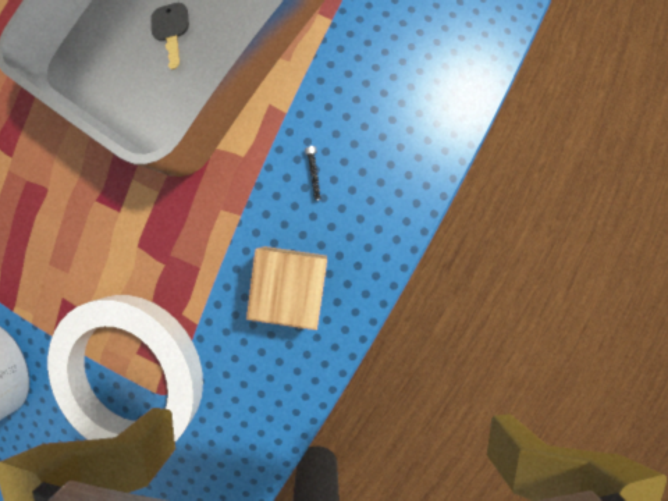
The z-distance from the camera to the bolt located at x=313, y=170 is 26.6 cm.
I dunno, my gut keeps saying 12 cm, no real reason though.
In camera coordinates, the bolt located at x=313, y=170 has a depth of 26.6 cm.
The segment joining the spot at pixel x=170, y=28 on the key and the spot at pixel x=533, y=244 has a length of 84.4 cm.
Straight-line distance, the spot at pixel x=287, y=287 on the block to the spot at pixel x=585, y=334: 92.2 cm.
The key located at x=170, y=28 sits 25.8 cm from the camera.
